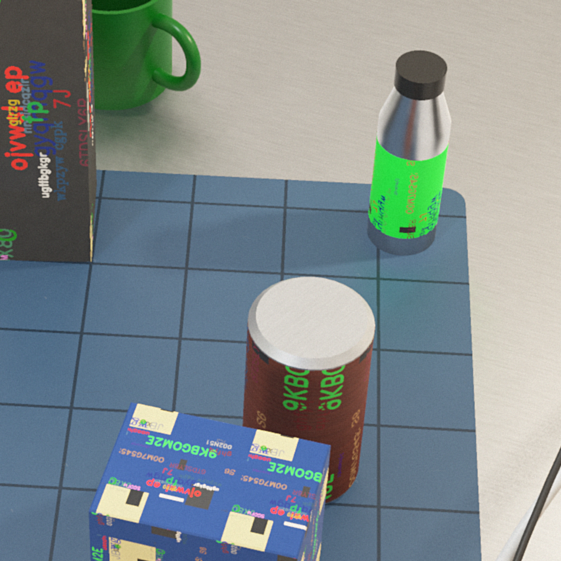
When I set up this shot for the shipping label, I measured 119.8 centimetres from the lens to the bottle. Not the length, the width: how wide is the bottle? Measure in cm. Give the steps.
Depth = 119.8 cm (from the question)
Endpoints: (375, 148), (446, 157)
Span in the image = √((446 − 375)² + (157 − 148)²) = 72 px
Focal length ≈ 2010 px
True span = depth × span in the image / focal length = 119.8 × 72 / 2010 = 4.3 cm
